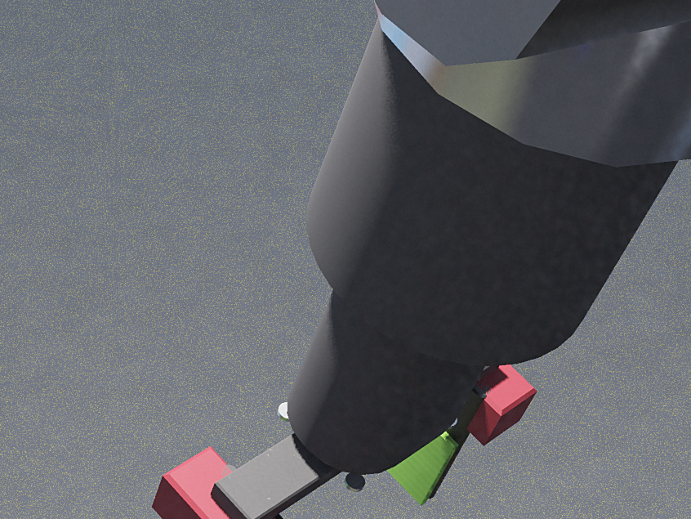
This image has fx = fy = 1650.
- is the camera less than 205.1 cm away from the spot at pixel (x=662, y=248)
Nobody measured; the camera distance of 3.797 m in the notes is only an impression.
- no
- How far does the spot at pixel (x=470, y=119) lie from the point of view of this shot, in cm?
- 29.9 cm
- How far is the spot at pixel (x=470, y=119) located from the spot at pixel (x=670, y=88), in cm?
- 3.8 cm
